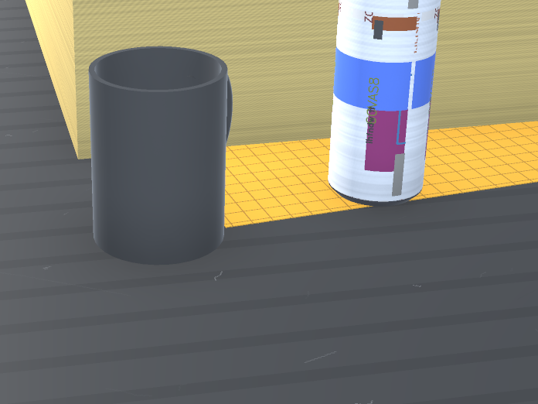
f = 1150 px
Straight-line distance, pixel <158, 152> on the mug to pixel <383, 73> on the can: 134 millimeters.
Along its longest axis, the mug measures 114 millimeters.
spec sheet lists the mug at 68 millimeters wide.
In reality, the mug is 68 millimeters wide.
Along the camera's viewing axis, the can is 615 millimeters out.
